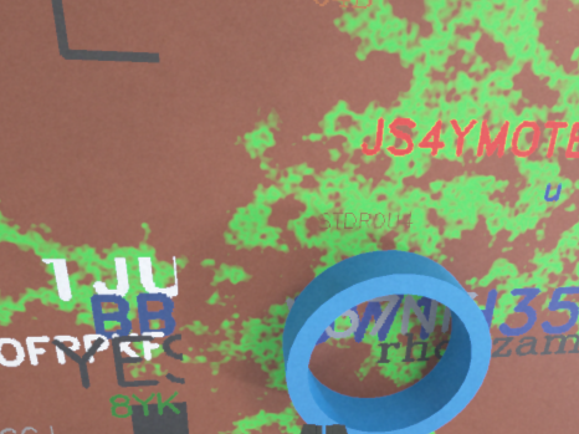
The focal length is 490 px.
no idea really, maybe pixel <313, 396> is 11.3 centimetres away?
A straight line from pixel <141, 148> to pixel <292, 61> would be 6.8 centimetres long.
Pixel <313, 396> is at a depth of 22.4 centimetres.
